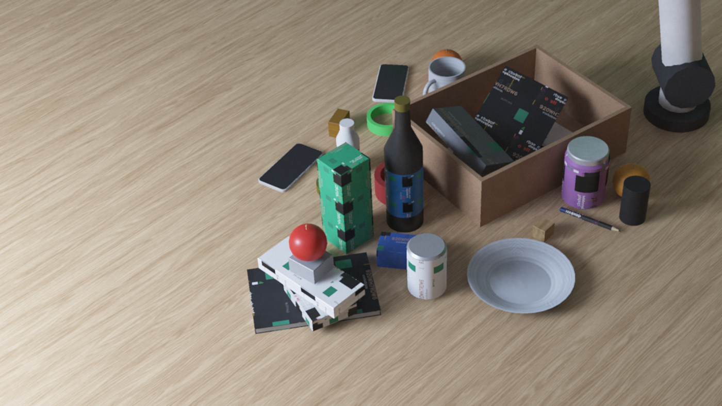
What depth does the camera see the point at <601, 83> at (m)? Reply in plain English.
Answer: The z-distance from the camera to the point at <601, 83> is 2.71 metres.
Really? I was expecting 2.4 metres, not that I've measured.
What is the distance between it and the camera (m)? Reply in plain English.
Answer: The distance from the camera to the point at <601, 83> is 2.71 metres.
